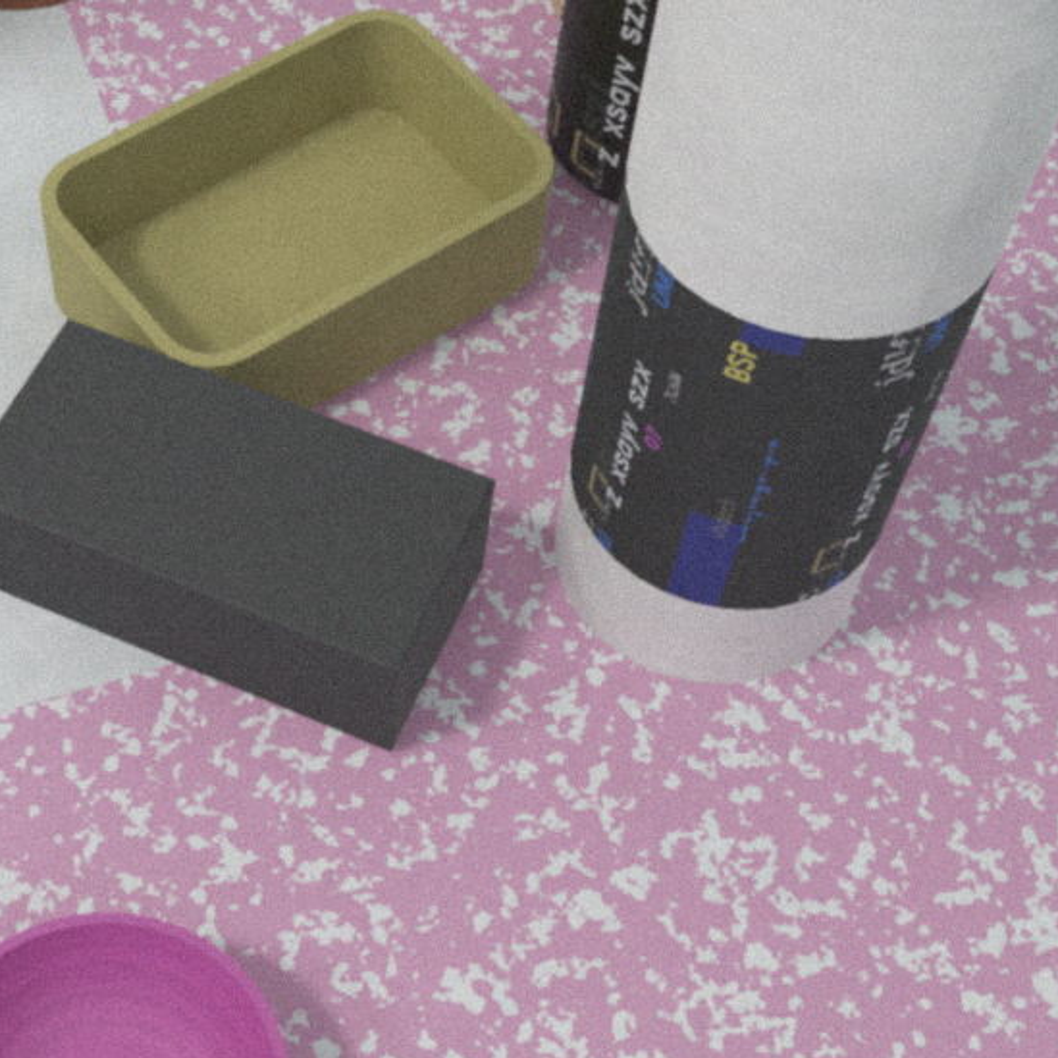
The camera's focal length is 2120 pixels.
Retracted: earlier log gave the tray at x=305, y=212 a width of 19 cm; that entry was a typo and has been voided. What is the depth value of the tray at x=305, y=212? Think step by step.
Actual span ≈ 14.6 cm
Edge pixels: (100, 328), (516, 114)
Span in pixels = √((516 − 100)² + (328 − 114)²) = 468 px
Distance = focal length × actual span / span in pixels = 2120 × 14.6 / 468 = 66.1 cm
